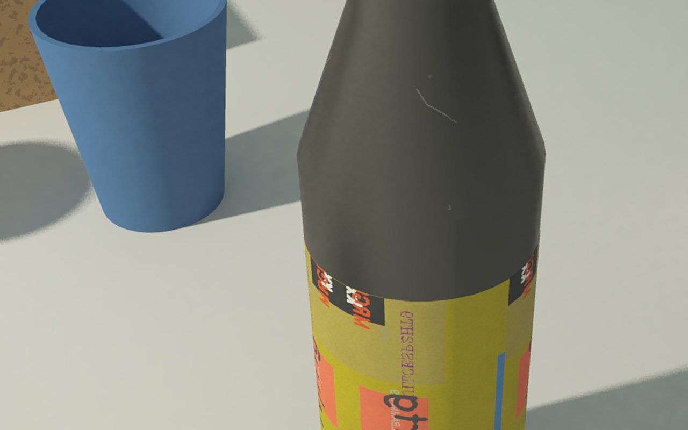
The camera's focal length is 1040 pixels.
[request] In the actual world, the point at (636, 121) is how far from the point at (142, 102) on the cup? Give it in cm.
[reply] About 24.9 centimeters
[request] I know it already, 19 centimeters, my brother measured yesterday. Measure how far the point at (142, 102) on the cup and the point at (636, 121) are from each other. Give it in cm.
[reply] 19 centimeters
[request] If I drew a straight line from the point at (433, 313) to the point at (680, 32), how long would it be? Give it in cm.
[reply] About 31.3 centimeters
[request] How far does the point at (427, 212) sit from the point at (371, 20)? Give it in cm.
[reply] About 3.3 centimeters
